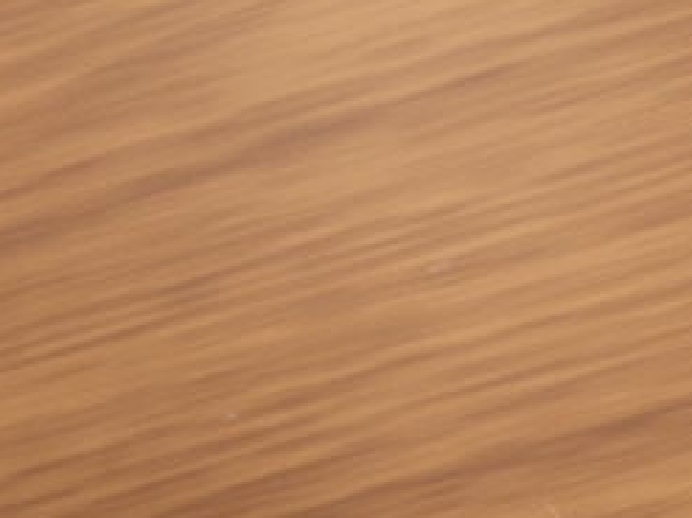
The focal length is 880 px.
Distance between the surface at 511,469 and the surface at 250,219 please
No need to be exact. approx. 8 cm
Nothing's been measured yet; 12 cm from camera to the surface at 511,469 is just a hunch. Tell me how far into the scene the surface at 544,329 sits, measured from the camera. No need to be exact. approx. 19 cm
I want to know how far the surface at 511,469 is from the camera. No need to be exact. approx. 20 cm
